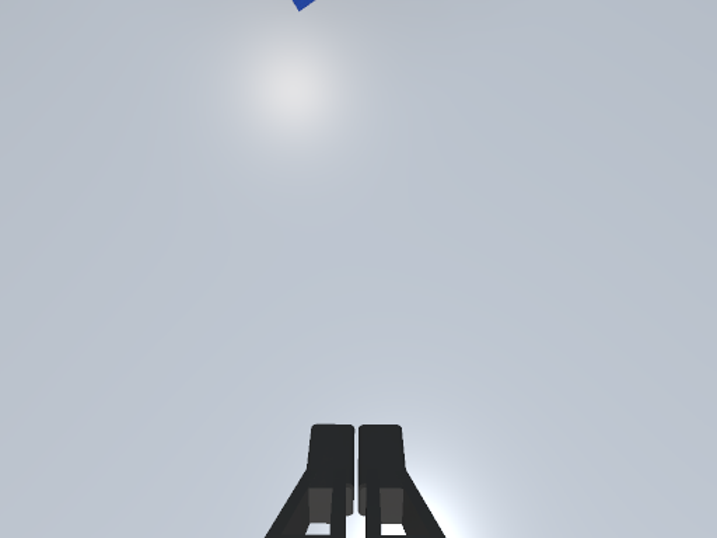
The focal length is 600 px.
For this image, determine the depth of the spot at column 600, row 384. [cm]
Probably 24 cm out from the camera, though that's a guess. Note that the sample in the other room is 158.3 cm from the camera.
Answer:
19.1
